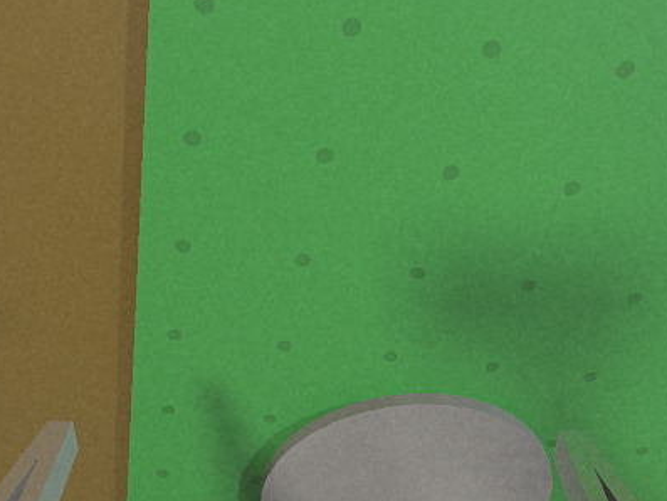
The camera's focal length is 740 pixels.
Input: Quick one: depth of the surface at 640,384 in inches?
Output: Maybe 8 inches.
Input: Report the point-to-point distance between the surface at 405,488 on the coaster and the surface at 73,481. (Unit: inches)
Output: 3.9 inches or so.
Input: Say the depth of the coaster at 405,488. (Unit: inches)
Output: Somewhere near 8.6 inches.
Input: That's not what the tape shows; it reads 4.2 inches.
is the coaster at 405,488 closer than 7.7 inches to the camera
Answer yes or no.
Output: yes
